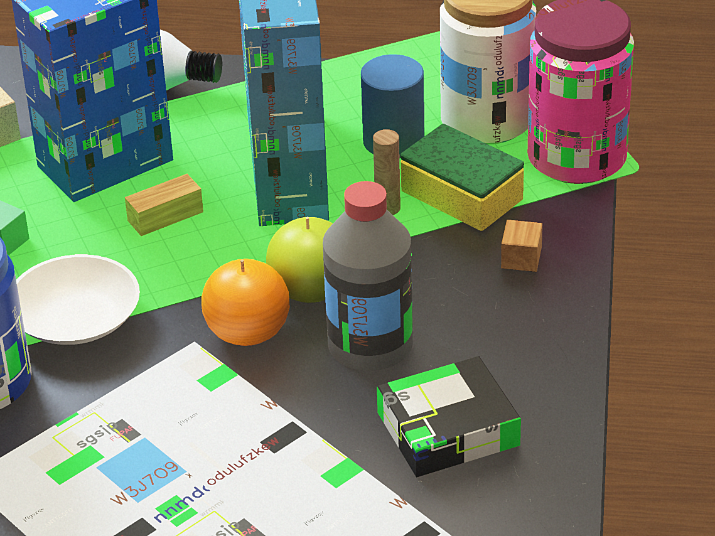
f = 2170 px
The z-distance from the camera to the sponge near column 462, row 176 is 1.73 m.
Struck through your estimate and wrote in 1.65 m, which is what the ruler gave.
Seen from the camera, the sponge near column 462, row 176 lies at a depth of 1.65 m.
